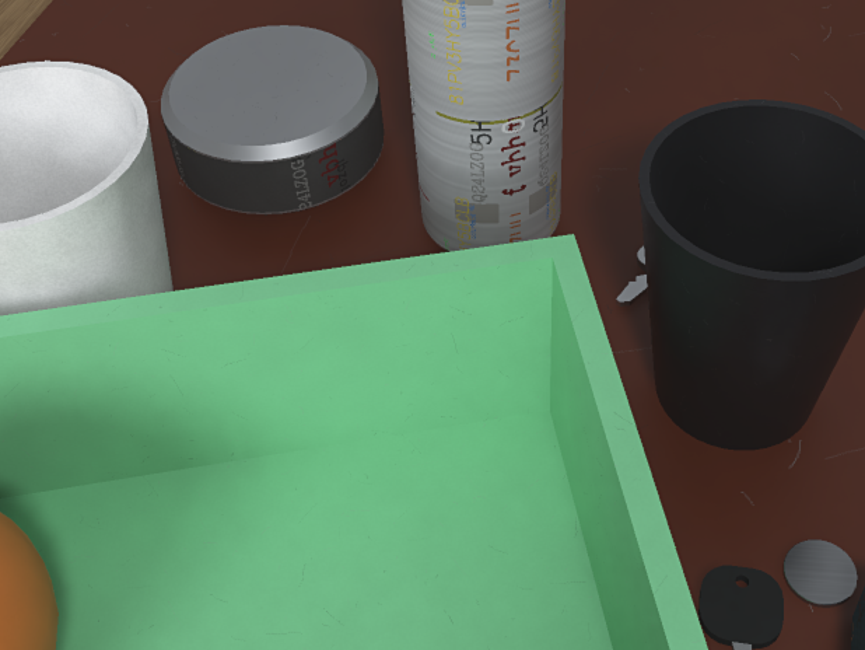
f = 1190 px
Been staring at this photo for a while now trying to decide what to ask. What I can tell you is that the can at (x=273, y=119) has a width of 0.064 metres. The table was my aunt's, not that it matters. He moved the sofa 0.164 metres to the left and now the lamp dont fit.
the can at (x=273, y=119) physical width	0.064 metres.
